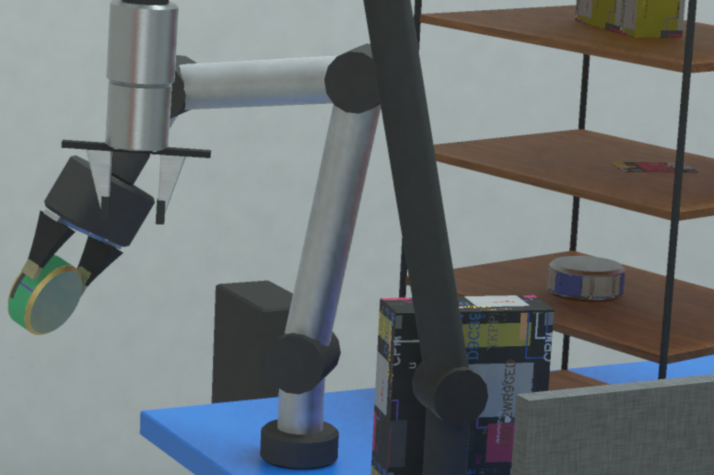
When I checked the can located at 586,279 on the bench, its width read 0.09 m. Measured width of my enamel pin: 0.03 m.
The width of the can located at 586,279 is 0.09 m.
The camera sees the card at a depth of 2.82 m.
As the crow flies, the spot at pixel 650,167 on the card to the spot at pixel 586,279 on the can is 0.15 m.
